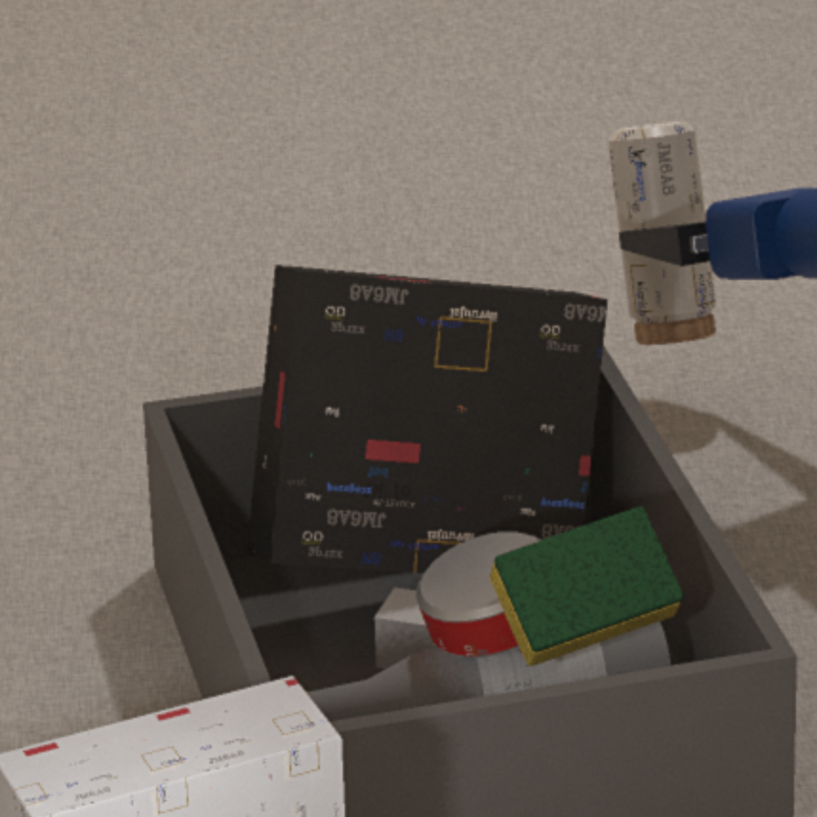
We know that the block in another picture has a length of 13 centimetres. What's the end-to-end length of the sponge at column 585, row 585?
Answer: That's around 10 centimetres.
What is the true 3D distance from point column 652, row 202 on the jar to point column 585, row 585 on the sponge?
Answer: It comes to 44 centimetres.
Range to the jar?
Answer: About 258 centimetres.
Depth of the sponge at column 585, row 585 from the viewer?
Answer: Estimated at 221 centimetres.
